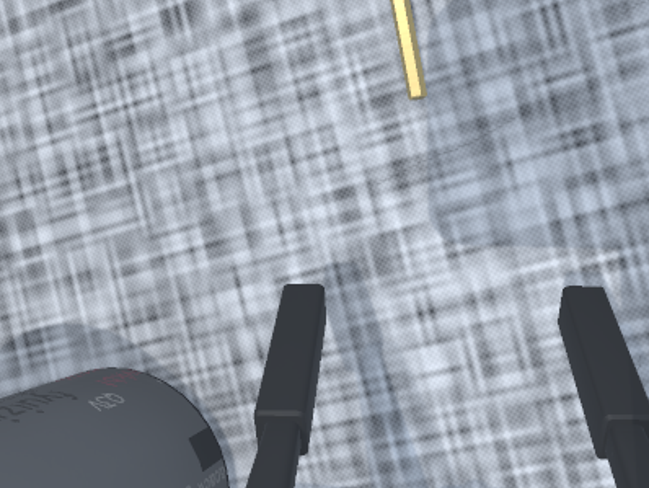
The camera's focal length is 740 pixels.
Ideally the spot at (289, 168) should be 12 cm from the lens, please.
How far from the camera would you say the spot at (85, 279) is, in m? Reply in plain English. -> Somewhere near 0.173 m.
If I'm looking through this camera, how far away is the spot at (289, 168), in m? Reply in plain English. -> Looks like 0.158 m.
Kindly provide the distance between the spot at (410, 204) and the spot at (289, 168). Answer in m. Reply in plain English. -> I'd say 0.027 m.
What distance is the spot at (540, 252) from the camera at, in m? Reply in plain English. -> The depth is 0.143 m.
